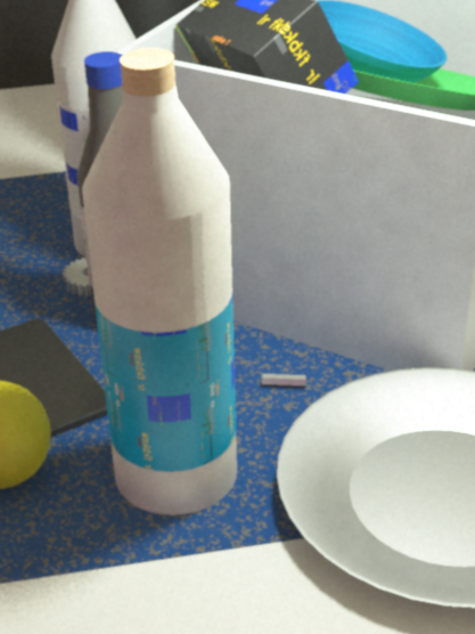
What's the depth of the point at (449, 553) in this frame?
74 centimetres.

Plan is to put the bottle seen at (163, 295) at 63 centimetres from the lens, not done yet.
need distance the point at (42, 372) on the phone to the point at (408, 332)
29 centimetres.

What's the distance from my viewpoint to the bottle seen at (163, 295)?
68 centimetres.

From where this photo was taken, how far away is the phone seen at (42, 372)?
91 centimetres.

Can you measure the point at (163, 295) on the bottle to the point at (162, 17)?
44 centimetres.

